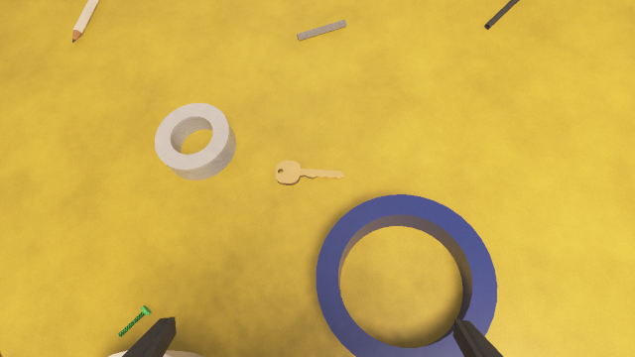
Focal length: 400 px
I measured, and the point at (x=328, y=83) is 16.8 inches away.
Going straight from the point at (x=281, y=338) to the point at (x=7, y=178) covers 13.1 inches.
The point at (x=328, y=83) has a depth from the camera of 16.8 inches.
